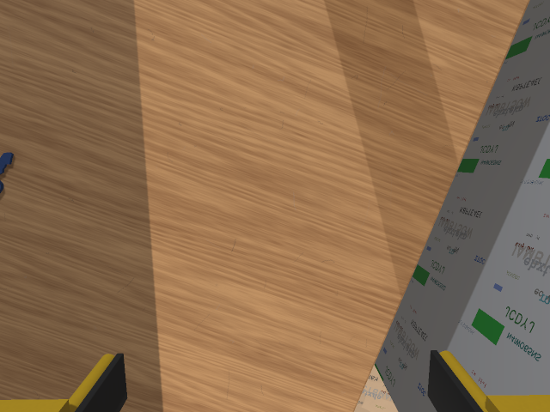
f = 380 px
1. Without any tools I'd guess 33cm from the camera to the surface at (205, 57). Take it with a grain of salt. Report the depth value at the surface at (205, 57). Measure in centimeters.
26.4cm
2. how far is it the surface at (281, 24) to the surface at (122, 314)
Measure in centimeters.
24.2cm
